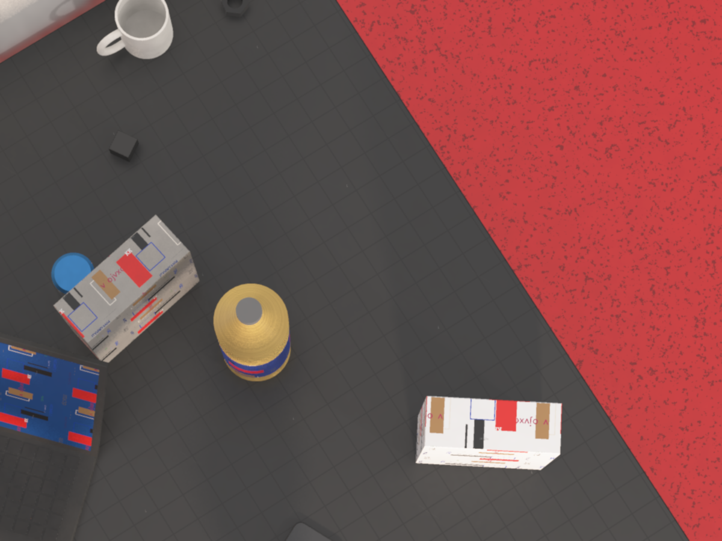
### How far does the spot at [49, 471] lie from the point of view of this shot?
2.75 meters

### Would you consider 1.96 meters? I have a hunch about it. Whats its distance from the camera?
2.75 meters

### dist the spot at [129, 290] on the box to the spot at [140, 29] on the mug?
0.43 meters

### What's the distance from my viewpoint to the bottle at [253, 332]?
2.52 meters

